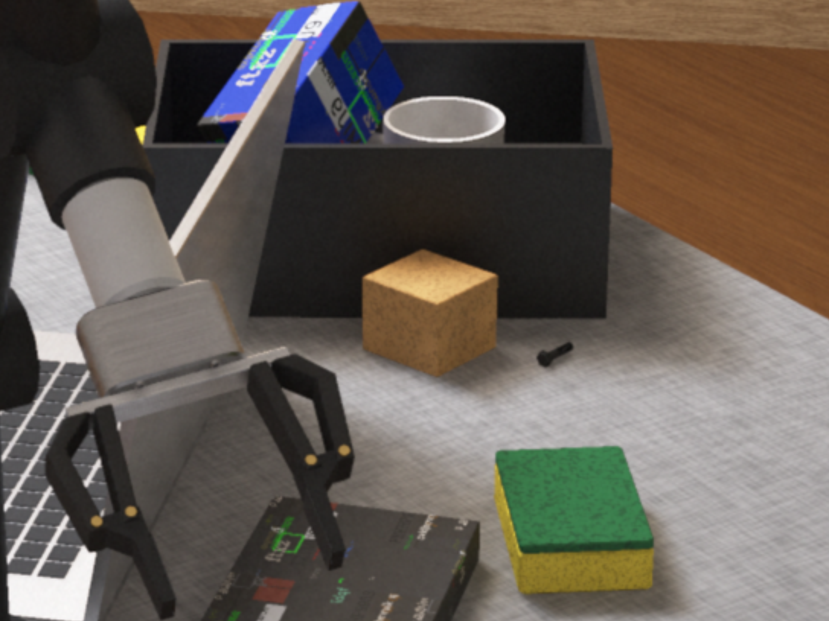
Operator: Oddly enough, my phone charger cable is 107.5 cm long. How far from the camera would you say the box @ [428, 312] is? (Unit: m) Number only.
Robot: 1.97
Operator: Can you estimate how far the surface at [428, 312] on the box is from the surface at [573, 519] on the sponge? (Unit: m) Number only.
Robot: 0.26
